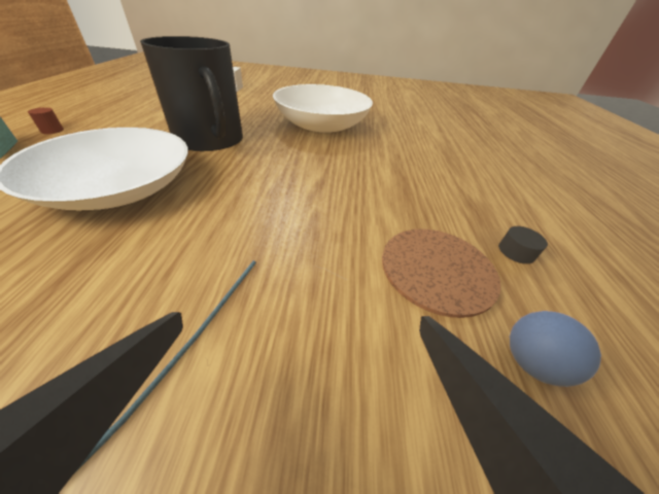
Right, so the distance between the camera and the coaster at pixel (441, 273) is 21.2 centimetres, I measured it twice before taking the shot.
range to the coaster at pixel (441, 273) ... 21.2 centimetres.
